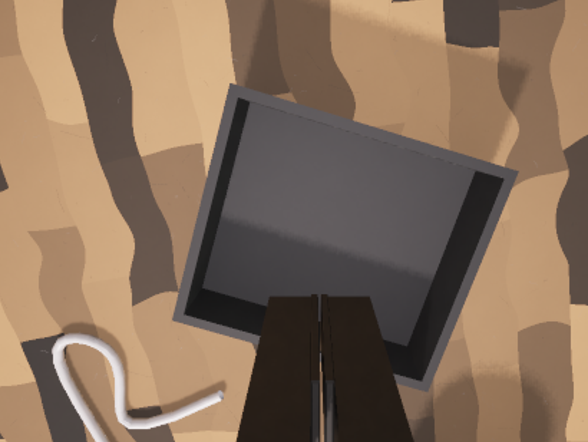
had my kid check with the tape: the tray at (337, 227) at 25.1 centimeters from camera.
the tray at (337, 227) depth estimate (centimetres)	25.1
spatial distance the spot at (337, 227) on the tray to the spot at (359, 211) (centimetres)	1.7
